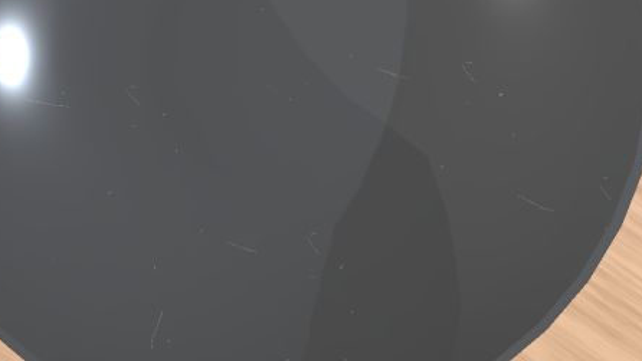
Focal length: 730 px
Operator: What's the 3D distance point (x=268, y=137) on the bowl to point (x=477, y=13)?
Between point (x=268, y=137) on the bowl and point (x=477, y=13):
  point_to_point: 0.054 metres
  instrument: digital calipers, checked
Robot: 0.054 metres.
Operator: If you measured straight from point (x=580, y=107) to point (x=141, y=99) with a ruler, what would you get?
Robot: 0.095 metres.
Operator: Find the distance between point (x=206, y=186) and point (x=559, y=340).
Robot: 0.095 metres.
